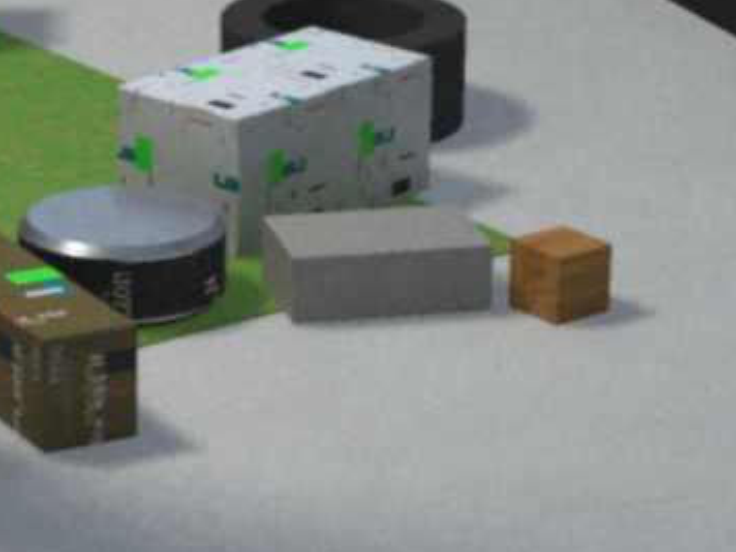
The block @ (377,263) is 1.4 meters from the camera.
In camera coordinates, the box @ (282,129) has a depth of 1.46 meters.
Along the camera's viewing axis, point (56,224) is 1.4 meters out.
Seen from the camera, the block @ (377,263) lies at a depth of 1.4 meters.
